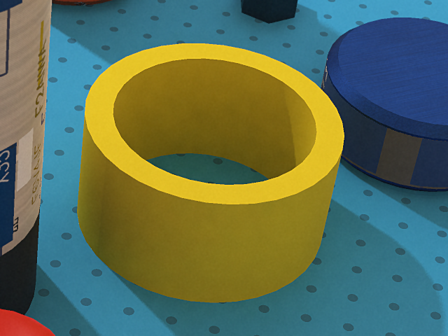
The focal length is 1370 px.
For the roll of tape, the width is 9 cm.
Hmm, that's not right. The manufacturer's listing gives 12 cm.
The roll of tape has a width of 12 cm.
